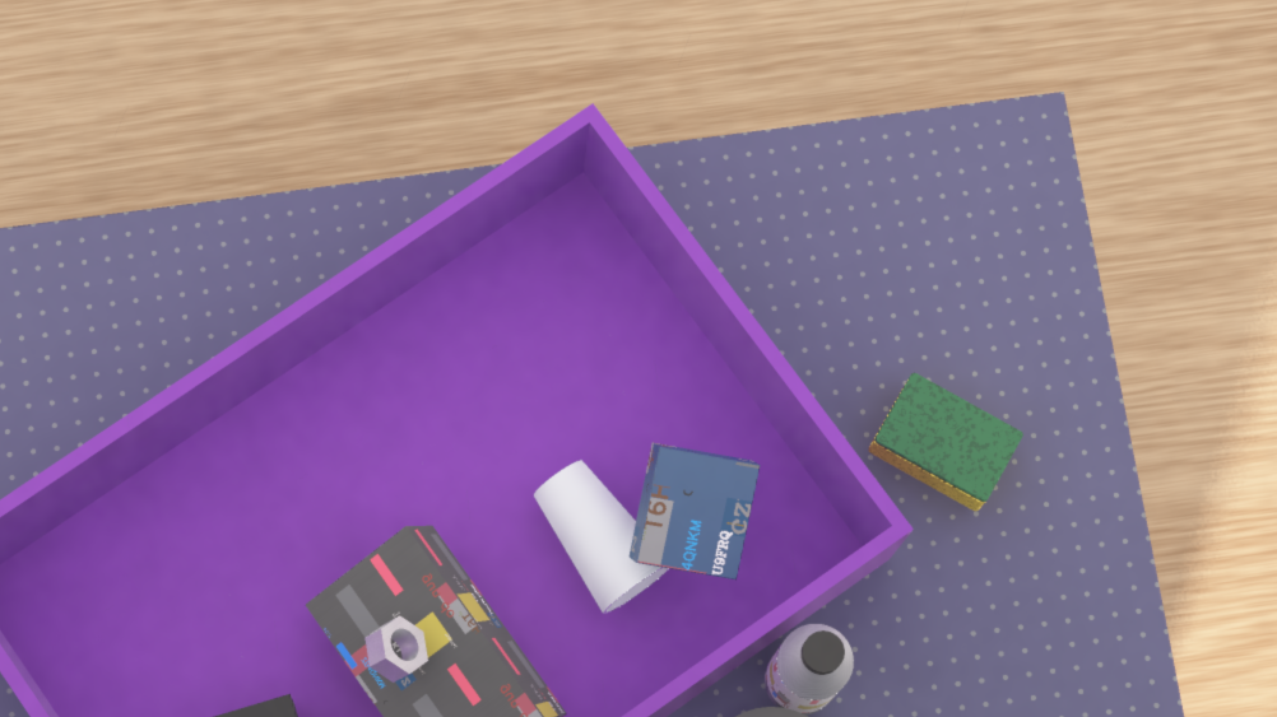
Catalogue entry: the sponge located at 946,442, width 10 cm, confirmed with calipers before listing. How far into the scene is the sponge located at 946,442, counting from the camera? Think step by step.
Physical size: about 10.0 cm, as given
Opposite edges: (890, 411), (1001, 473)
Apparent size = sqrt((1001 - 890)^2 + (473 - 411)^2) = 127 px
Focal length: about 2760 px
Distance from the camera = focal length * physical size / apparent size = 2760 * 10.0 / 127 = 217.3 cm
